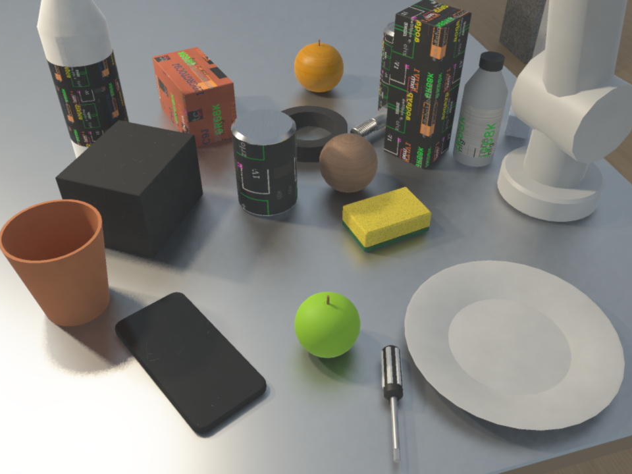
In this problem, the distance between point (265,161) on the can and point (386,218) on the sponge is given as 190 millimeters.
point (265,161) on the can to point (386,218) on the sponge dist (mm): 190
